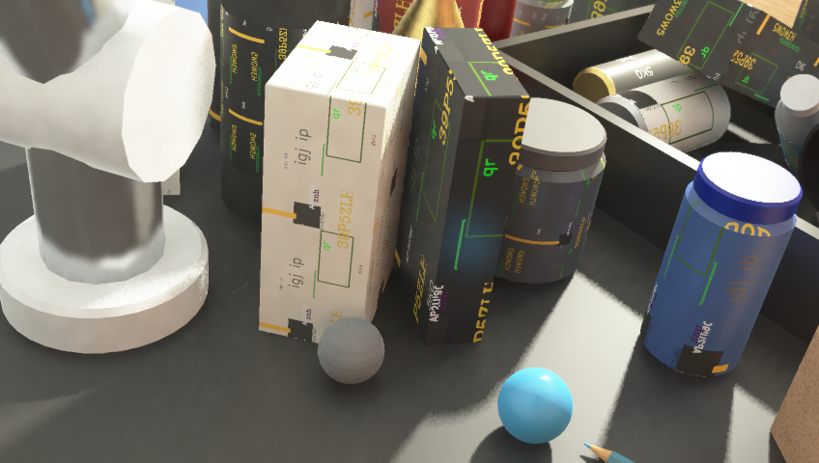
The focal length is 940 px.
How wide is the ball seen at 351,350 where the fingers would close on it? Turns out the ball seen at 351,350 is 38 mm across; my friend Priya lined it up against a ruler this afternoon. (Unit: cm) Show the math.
True span ≈ 3.8 cm (from the question)
So the width is 3.8 cm.
